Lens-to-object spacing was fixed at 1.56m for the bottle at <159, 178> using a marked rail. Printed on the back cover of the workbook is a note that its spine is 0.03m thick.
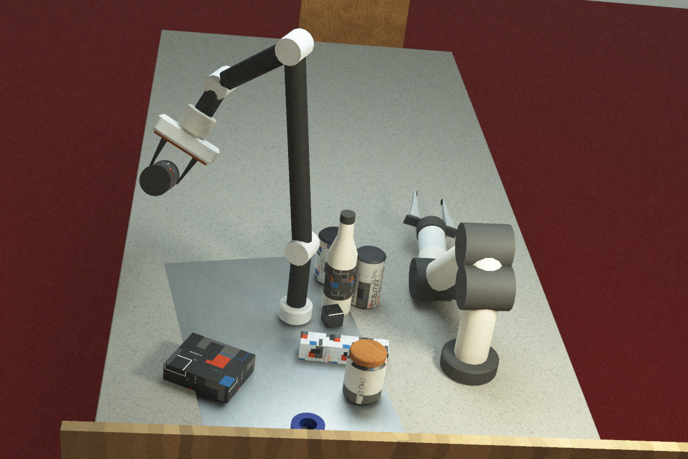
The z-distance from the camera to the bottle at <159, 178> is 1.56m.
